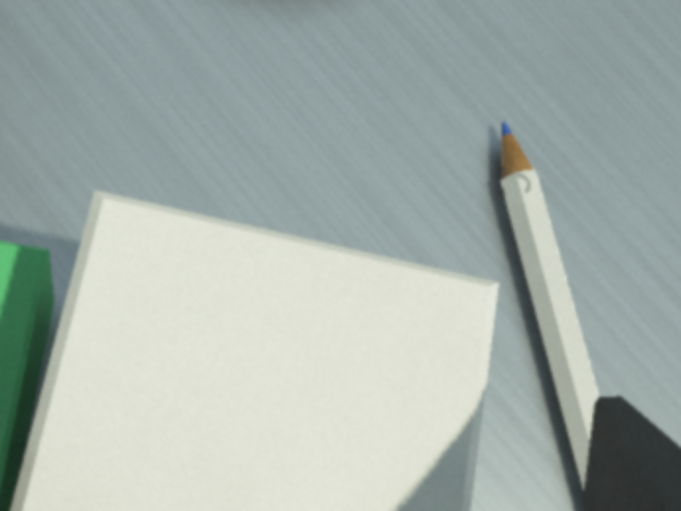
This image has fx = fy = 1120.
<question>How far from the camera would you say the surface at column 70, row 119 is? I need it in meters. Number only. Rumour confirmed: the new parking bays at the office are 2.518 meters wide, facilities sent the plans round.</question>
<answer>0.196</answer>
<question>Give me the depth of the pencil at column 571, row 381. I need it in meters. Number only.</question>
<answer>0.19</answer>
